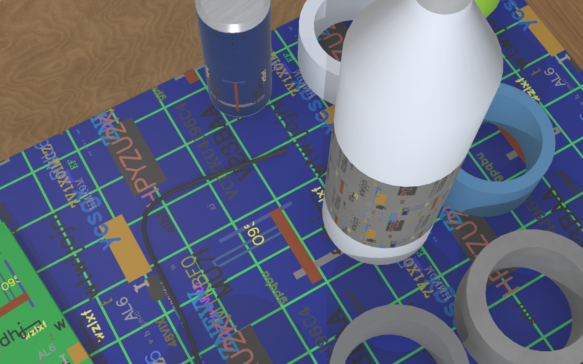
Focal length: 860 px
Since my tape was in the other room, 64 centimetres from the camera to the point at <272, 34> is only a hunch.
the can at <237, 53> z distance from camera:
62 centimetres
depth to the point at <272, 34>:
75 centimetres
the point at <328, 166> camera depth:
60 centimetres
